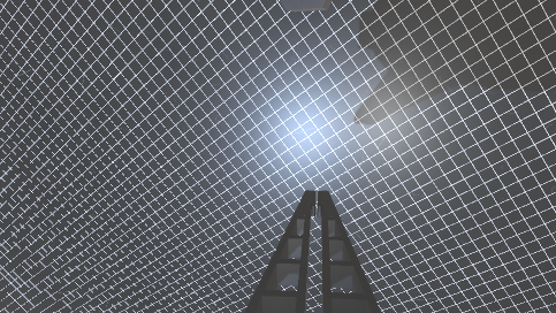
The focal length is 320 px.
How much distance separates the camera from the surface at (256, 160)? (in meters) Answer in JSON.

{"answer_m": 0.256}

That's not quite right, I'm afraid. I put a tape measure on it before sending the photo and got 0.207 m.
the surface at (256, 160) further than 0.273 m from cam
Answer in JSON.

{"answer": false}

